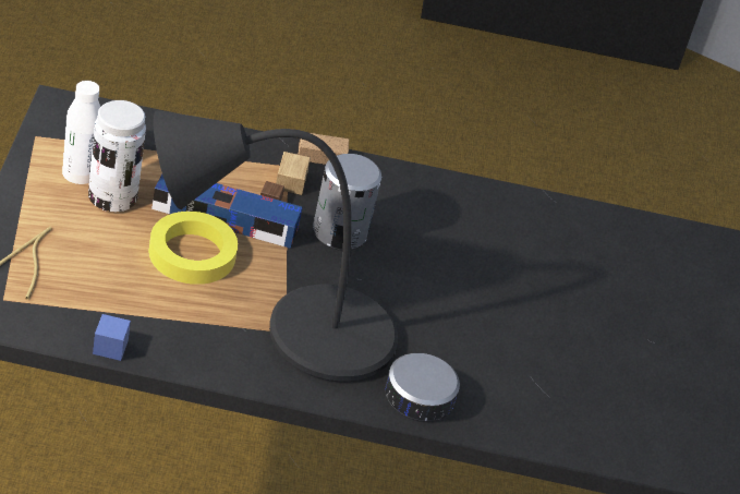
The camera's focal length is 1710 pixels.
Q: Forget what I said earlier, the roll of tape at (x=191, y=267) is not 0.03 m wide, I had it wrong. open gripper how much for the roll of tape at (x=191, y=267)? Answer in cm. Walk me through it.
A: Depth ≈ 218.4 cm
Endpoints: (149, 248), (237, 248)
Apparent size = 237 − 149 = 88 px
Actual size = depth × apparent size ÷ focal length = 218.4 × 88 ÷ 1710 = 11.2 cm
